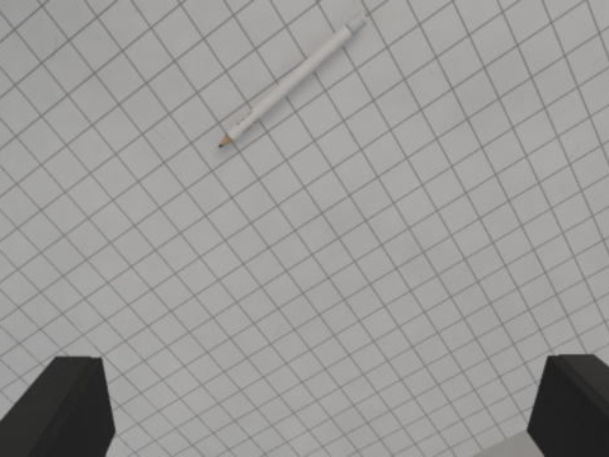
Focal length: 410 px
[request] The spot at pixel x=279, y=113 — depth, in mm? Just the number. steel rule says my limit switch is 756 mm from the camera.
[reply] 247
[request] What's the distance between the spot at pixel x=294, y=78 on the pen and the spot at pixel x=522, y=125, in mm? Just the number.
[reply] 143
